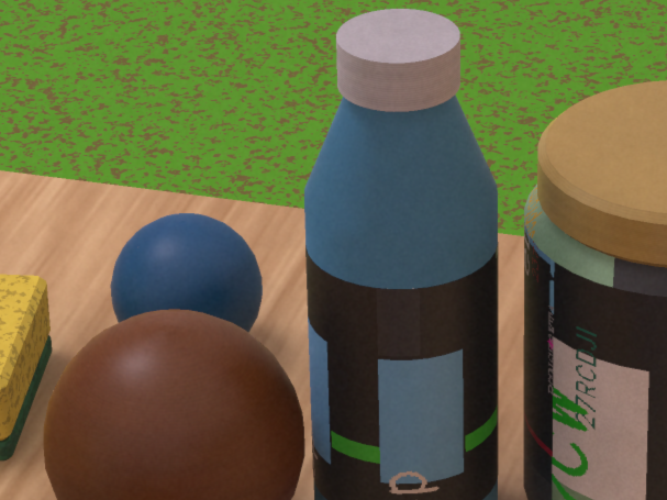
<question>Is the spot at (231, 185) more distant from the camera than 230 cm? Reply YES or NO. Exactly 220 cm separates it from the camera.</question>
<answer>NO</answer>
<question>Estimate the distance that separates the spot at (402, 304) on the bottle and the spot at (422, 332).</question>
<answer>Roughly 0.8 cm</answer>
